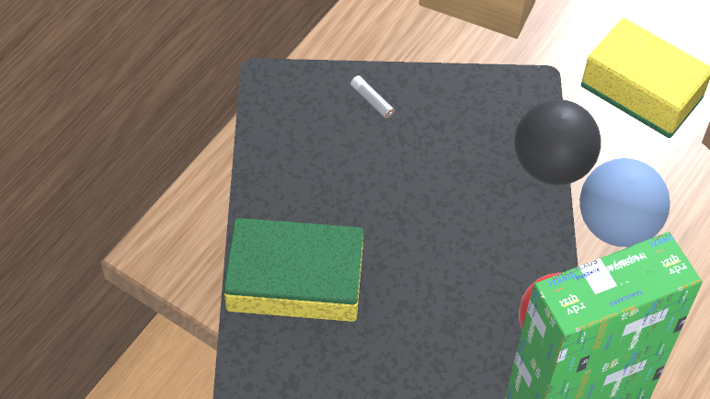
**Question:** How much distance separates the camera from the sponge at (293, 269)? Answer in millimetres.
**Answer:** 1000mm

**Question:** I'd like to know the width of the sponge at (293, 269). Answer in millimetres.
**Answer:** 68mm

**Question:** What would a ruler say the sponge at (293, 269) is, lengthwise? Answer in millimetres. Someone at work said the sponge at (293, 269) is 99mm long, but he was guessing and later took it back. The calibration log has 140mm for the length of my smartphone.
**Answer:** 96mm

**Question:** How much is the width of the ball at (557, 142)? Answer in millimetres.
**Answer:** 65mm

